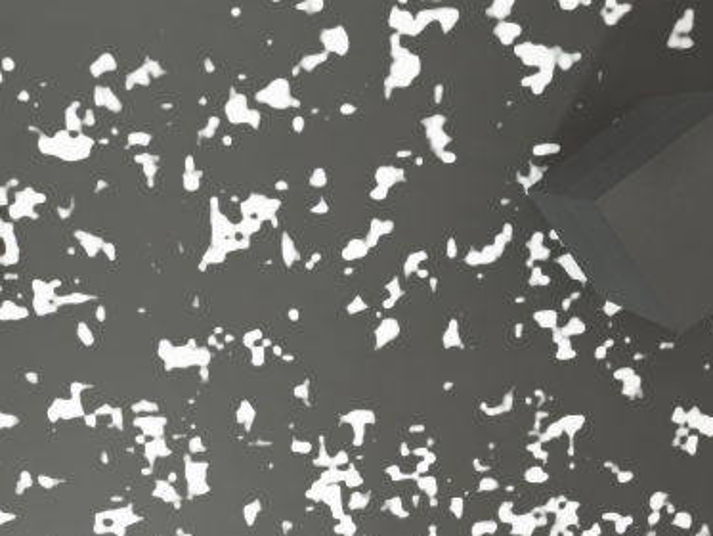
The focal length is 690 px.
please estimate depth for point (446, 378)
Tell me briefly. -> The camera is 20 cm from point (446, 378).
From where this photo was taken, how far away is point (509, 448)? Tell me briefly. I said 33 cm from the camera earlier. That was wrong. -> It's about 20.7 cm away.
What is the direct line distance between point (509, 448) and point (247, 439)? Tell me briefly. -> It's about 7.7 cm.
